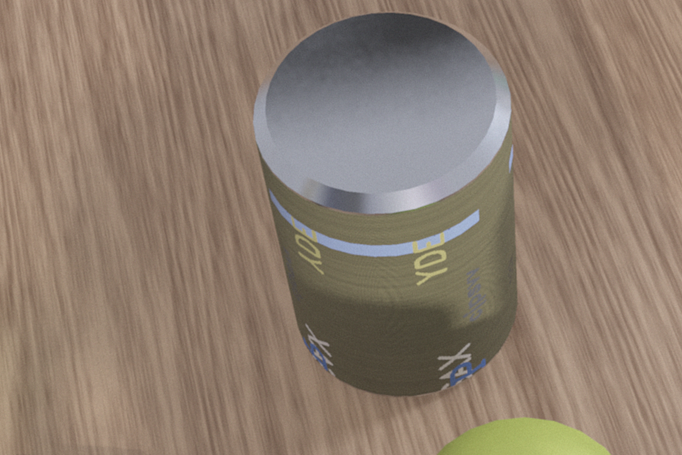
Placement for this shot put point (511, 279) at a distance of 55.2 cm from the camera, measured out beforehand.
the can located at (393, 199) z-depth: 48 cm
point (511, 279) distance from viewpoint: 55.2 cm
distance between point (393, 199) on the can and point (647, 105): 17.9 cm
